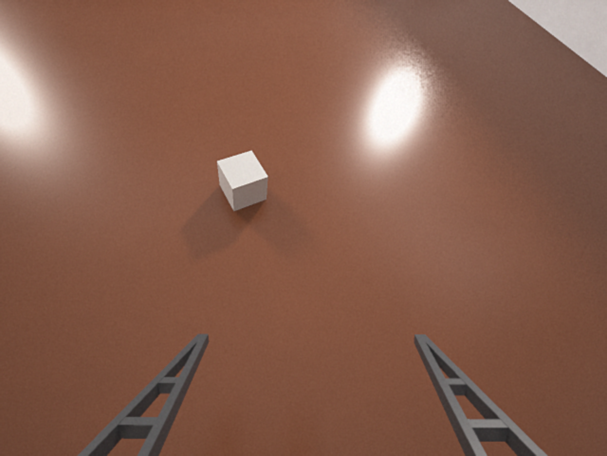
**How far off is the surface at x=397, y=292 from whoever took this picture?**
around 0.376 m

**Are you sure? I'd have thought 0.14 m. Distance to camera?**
around 0.376 m

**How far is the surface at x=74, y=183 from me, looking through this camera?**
around 0.394 m

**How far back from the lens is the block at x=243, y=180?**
around 0.375 m

